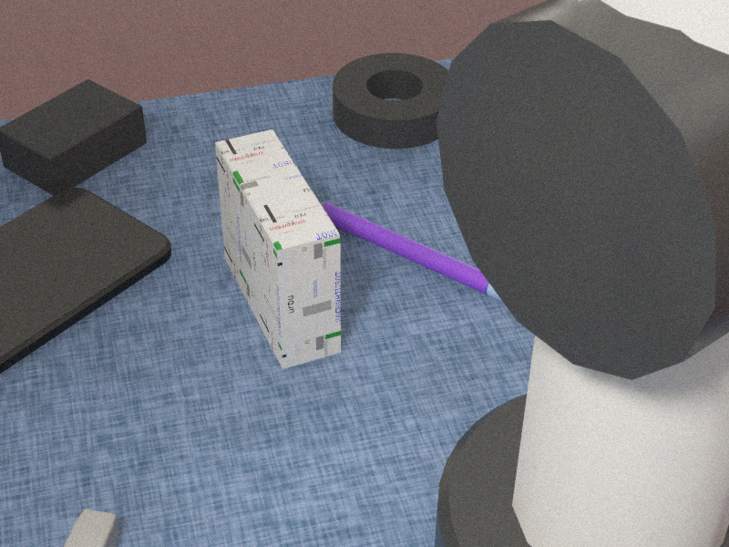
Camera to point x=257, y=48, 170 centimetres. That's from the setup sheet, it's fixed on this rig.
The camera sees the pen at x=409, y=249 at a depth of 50.9 centimetres.
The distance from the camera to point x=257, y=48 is 170 centimetres.
